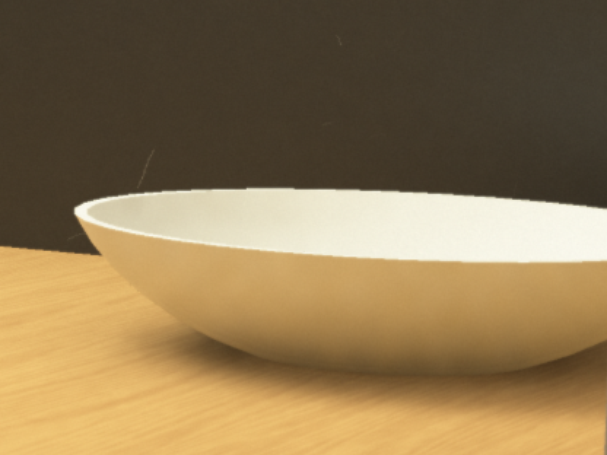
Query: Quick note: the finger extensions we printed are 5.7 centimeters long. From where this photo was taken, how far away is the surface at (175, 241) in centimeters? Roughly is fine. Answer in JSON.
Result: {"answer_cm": 76}
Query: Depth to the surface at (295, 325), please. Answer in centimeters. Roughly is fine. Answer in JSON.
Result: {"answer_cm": 76}
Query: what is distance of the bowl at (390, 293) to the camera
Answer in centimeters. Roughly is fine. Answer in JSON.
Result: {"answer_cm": 74}
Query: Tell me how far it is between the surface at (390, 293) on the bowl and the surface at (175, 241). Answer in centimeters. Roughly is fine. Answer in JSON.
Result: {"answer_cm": 5}
